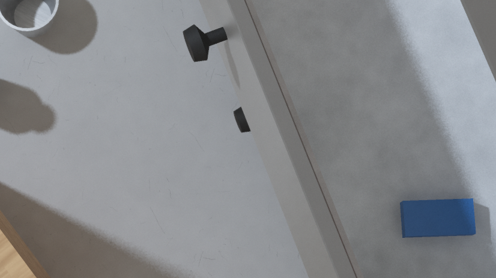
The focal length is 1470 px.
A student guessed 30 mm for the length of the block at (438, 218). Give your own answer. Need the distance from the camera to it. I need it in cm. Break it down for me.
Actual size ≈ 5.4 cm
Edges: (401, 219), (473, 216)
Apparent size = √((473 − 401)² + (219 − 216)²) = 72 px
Distance = focal length × actual size / apparent size = 1470 × 5.4 / 72 = 110.3 cm
